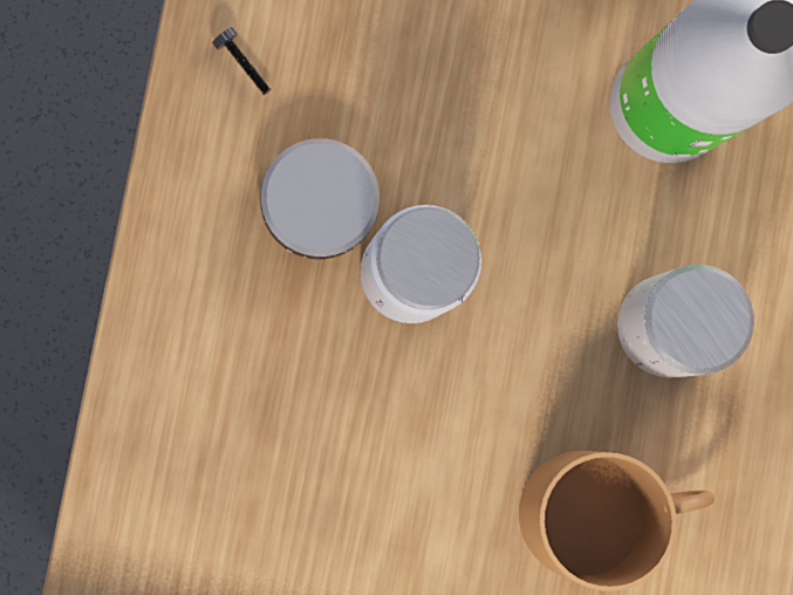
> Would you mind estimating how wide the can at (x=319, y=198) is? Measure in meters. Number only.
0.08
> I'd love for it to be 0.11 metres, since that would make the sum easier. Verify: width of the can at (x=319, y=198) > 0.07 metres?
yes
